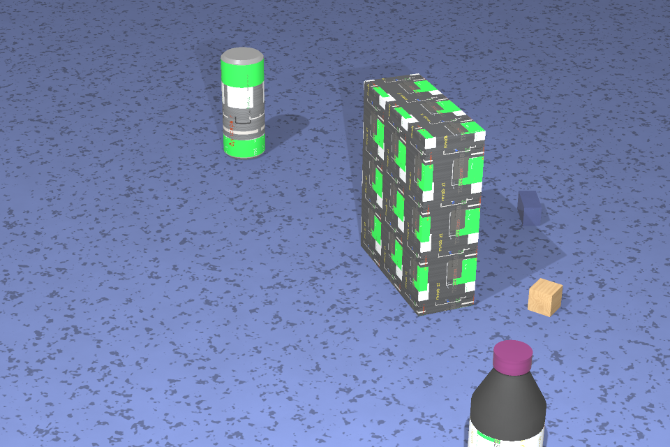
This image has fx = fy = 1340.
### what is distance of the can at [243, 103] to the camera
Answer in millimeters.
1655 mm.

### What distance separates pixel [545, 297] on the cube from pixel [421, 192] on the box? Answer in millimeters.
177 mm.

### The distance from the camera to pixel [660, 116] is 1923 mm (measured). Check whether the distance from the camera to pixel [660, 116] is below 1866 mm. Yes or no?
No.

